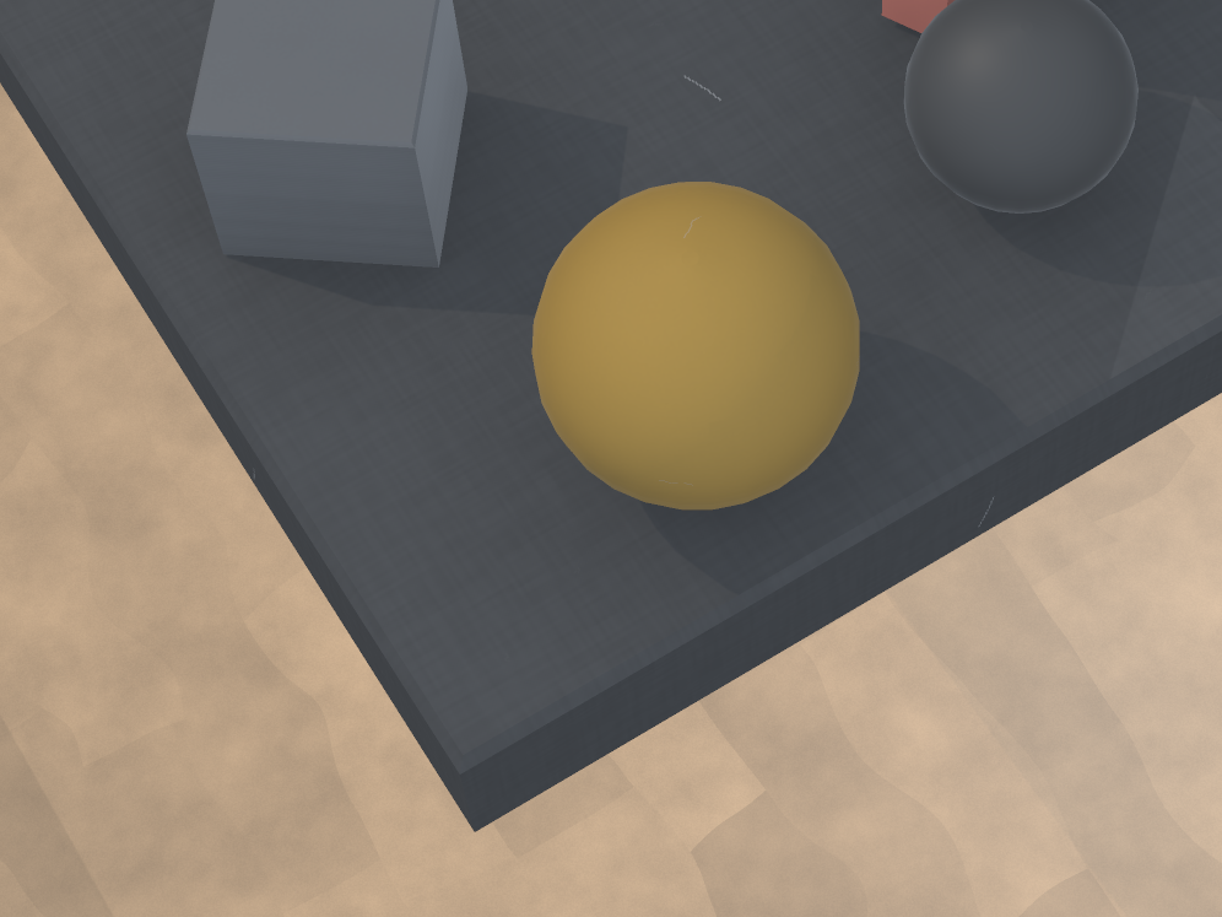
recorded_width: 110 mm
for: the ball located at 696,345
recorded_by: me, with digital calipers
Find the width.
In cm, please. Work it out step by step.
Actual size ≈ 11.0 cm (your figure)
There's nothing to calculate: the width is 11.0 cm.
